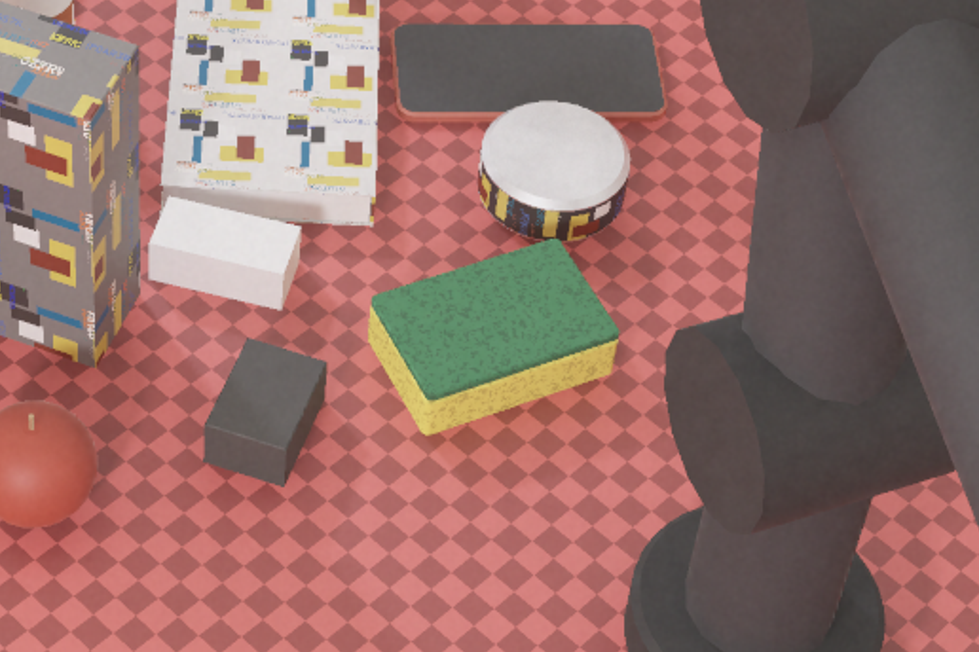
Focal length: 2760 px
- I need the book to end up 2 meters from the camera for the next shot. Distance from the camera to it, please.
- About 1.59 meters.
